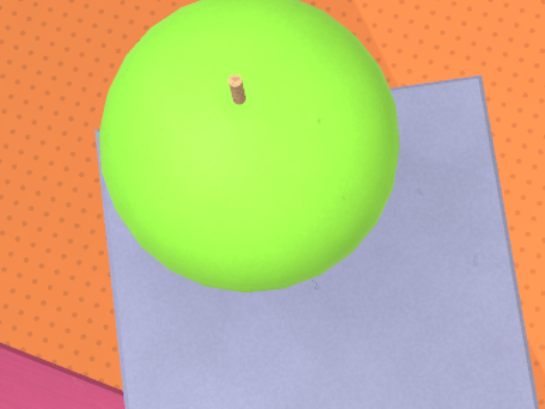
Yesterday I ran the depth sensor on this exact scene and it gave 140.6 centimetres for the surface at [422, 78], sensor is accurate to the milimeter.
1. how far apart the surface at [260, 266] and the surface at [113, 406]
Around 26.9 centimetres.
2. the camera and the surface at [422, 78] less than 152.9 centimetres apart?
Yep.
